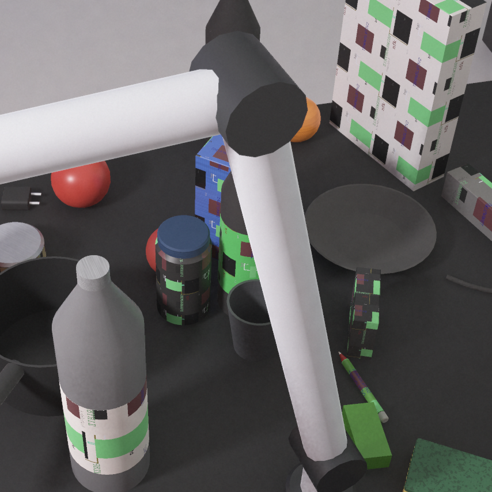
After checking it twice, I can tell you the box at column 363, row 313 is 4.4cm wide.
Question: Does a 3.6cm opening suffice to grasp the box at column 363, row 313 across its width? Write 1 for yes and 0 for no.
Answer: 0

